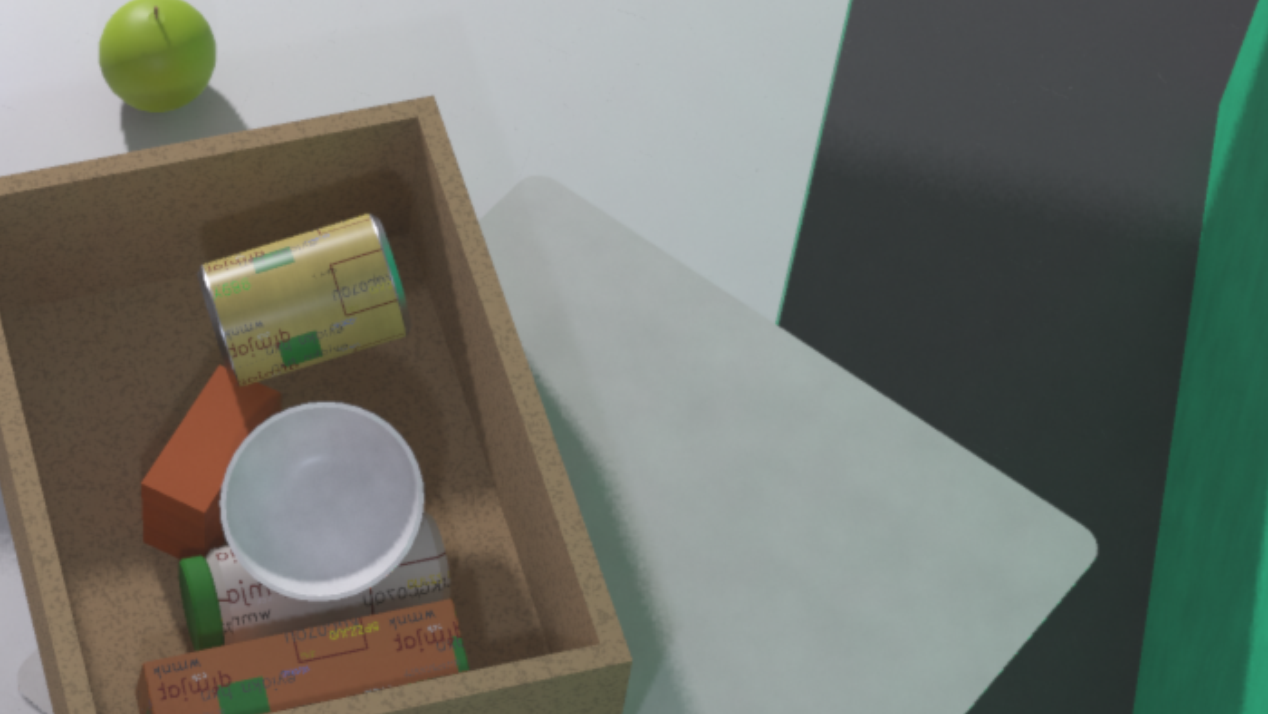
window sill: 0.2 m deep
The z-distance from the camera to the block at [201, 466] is 1.95 m.
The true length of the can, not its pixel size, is 0.11 m.
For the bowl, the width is 0.11 m.
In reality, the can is 0.07 m wide.
